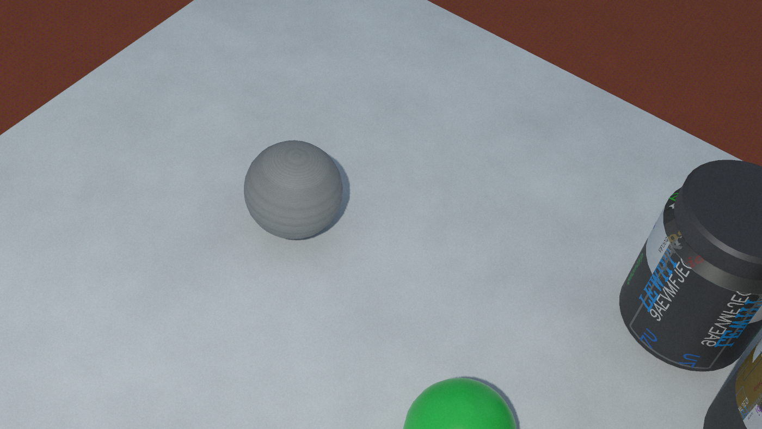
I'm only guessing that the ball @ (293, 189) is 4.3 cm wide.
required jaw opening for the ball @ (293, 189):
5.1 cm.
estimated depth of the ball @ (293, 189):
49.1 cm.
